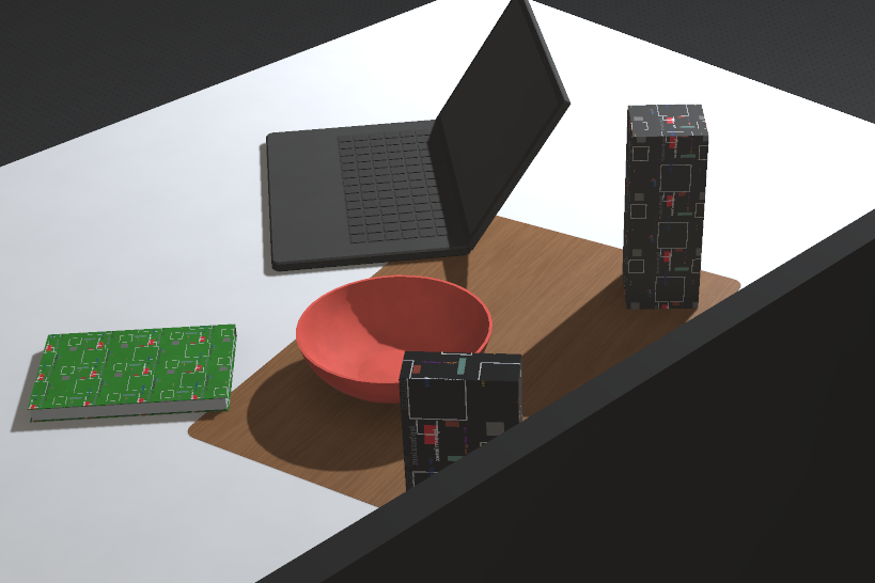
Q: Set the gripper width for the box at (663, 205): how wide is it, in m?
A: 0.08 meters
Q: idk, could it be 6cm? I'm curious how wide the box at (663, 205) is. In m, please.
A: 0.08 meters
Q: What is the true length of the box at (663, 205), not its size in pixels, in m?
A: 0.21 meters
